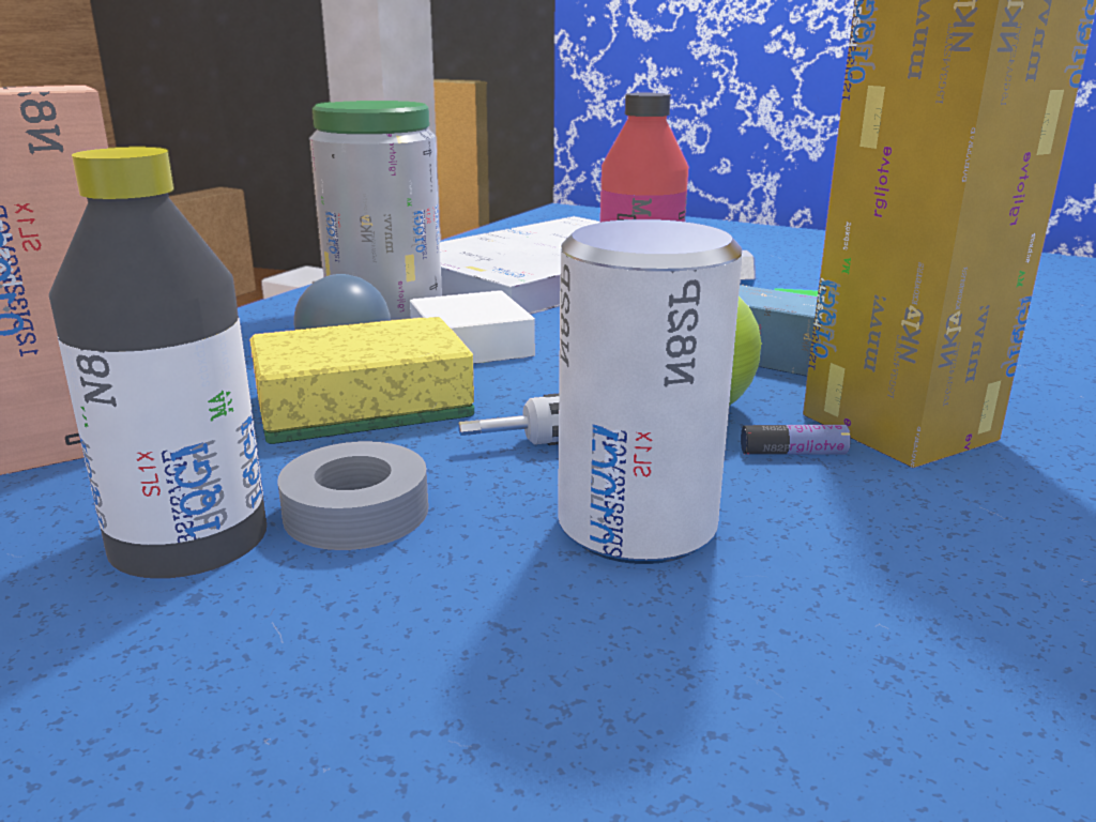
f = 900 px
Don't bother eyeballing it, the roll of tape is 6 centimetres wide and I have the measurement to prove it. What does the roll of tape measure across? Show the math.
Real size = 6.0 cm (your figure)
No estimate is needed, so the answer is 6.0 cm.
